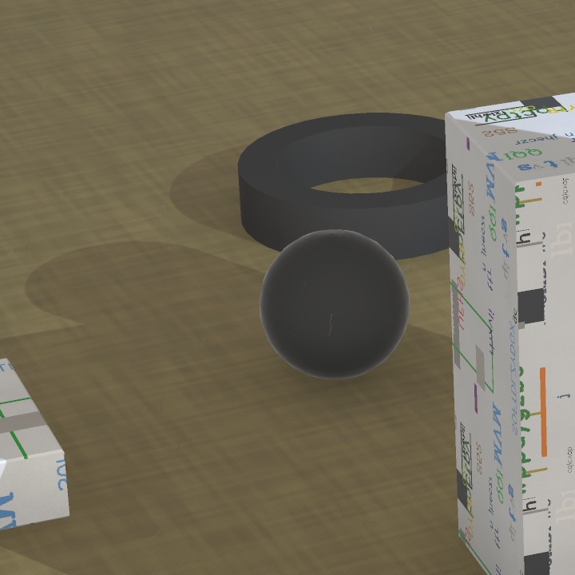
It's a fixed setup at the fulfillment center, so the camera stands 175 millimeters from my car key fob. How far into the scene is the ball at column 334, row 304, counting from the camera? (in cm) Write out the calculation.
True size ≈ 5.6 cm
Endpoints: (267, 271), (401, 337)
Apparent size = √((401 − 267)² + (337 − 271)²) = 149 px
Focal length ≈ 3250 px
Distance from the camera = focal length × true size ÷ apparent size = 3250 × 5.6 ÷ 149 = 122.1 cm
